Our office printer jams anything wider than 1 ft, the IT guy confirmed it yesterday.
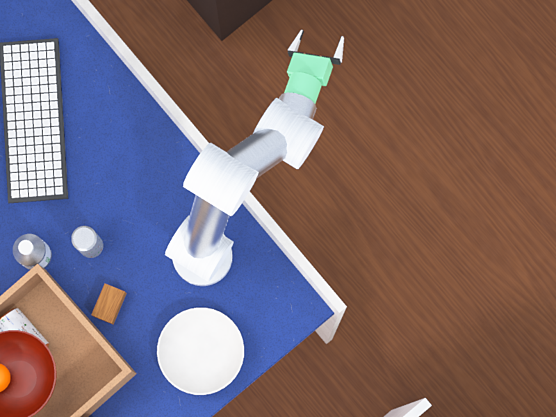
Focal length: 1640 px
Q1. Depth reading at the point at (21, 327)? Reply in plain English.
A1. The distance between the lens and the point at (21, 327) is 11.3 ft.

